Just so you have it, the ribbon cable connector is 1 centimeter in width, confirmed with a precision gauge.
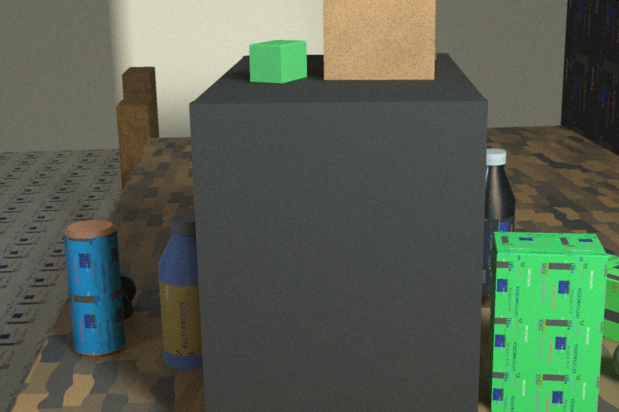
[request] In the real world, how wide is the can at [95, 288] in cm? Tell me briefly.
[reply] Just about 5.2 centimeters.
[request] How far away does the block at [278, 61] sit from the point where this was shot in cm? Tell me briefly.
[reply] Depth: 79.7 centimeters.
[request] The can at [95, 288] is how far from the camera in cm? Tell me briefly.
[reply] The camera is 93.2 centimeters from the can at [95, 288].
